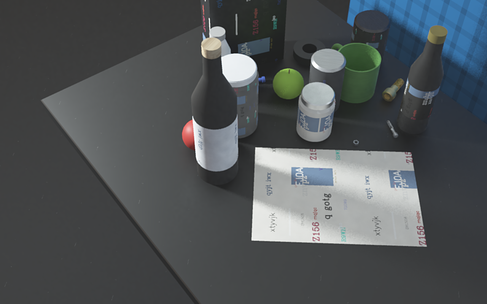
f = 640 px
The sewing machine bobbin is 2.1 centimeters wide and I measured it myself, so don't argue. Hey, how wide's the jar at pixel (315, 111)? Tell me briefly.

Looks like 6.6 centimeters.

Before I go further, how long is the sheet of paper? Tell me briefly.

Around 29.6 centimeters, longest side.

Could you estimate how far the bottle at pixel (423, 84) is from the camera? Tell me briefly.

115.4 centimeters, roughly.

